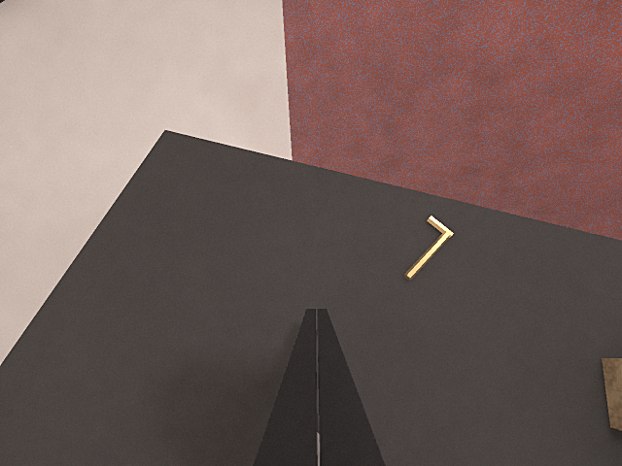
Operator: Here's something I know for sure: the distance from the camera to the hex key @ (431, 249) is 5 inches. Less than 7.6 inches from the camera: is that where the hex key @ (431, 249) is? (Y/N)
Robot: Y
